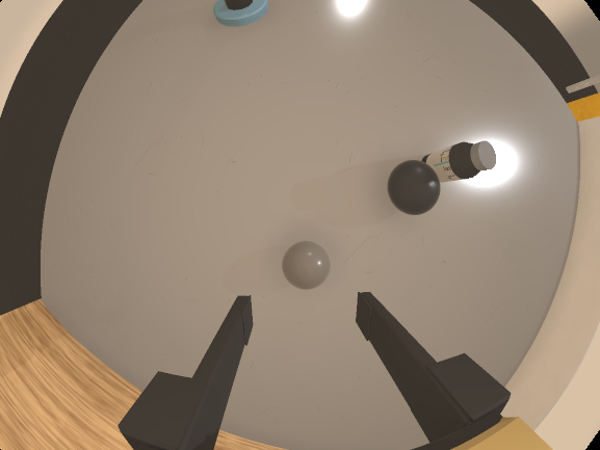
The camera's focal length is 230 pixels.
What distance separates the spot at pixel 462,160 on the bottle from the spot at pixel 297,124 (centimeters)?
20.2 cm
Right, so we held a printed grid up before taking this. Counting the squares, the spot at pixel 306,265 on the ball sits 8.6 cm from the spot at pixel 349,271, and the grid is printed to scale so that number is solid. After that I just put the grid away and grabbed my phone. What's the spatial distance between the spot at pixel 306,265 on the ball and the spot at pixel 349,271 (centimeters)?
8.6 cm
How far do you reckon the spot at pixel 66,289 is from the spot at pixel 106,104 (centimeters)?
38.2 cm
